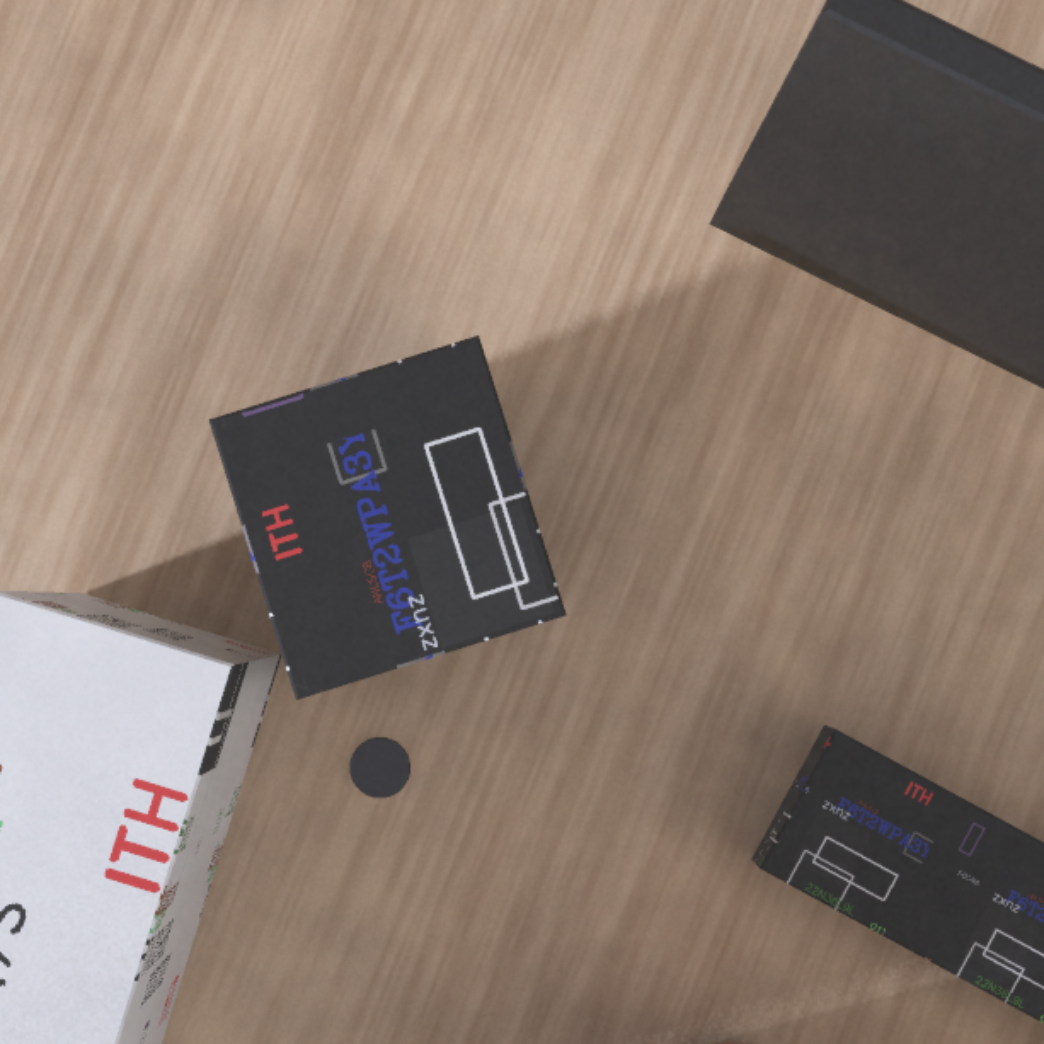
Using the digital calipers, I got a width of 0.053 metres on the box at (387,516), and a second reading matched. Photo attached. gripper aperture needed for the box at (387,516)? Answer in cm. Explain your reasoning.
Actual span ≈ 5.3 cm (your figure)
So the width is 5.3 cm.
